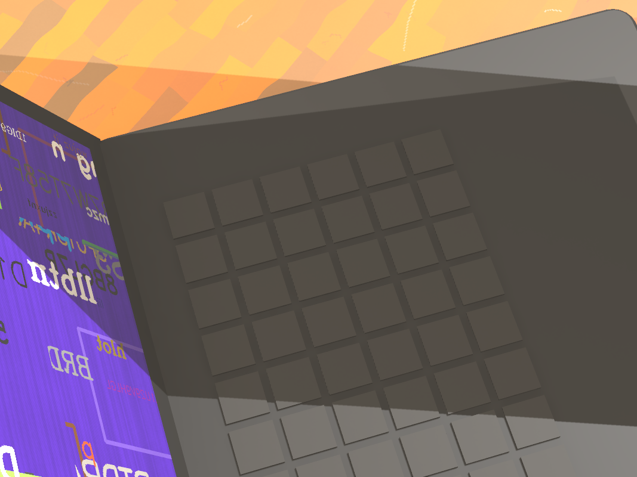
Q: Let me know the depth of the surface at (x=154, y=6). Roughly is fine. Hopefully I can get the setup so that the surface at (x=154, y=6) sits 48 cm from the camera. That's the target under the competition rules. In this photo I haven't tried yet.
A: About 59 cm.
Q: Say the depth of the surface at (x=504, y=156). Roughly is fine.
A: About 55 cm.
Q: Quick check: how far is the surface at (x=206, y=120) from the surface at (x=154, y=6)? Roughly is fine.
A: They're about 7 cm apart.
